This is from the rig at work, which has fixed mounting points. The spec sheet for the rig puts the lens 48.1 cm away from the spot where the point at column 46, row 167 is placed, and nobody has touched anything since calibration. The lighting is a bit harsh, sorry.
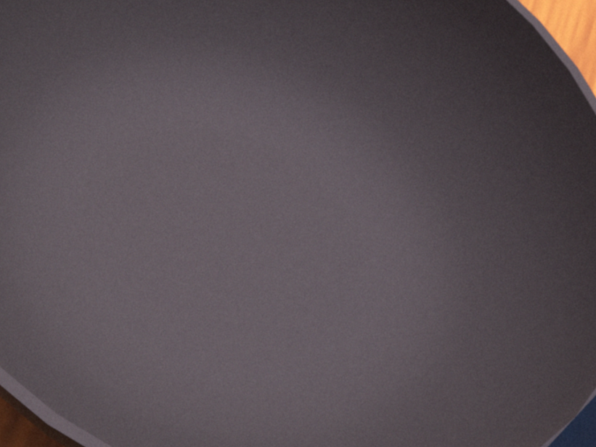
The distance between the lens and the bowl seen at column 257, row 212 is 49.7 cm.
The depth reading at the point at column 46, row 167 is 48.1 cm.
